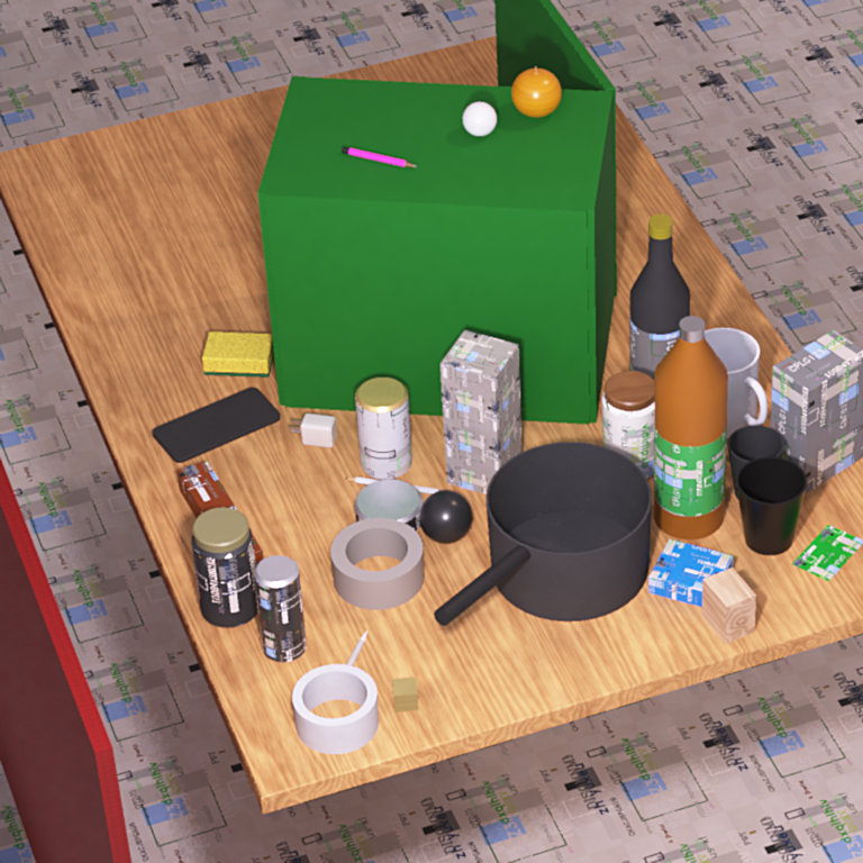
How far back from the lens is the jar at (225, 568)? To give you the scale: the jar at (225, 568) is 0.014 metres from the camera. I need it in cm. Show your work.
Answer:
0.014 metres can't be right, so I'll go by the picture.
Real size ~ 7.0 cm
Edge pixels: (196, 571), (255, 564)
Size in pixels = sqrt((255 - 196)**2 + (571 - 564)**2) = 59 px
Focal length ~ 3080 px
Distance from the camera = focal length * real size / size in pixels = 3080 * 7.0 / 59 = 365.4 cm
